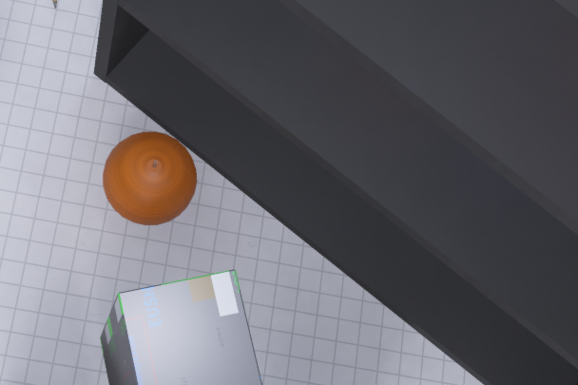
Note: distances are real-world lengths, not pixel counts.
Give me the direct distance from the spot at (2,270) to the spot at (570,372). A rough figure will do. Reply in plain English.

Approximately 43 cm.

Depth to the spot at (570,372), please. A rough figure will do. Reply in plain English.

About 82 cm.

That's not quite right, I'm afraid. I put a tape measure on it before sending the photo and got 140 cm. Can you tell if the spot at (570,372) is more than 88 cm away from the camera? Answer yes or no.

yes

